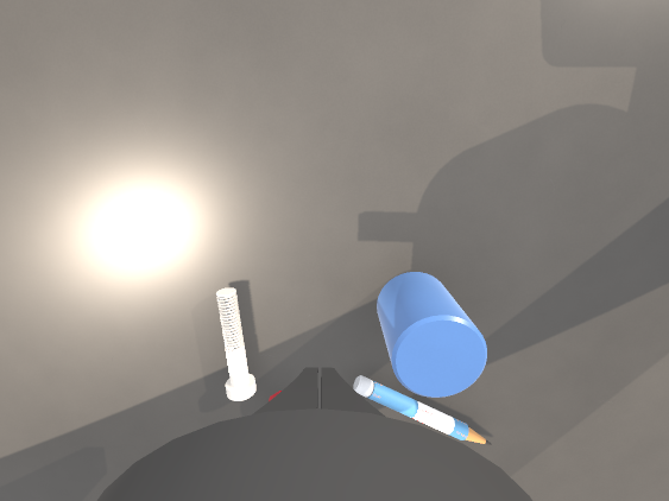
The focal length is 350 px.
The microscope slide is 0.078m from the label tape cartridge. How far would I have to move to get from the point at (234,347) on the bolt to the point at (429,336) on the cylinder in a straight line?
The distance is about 0.097m.
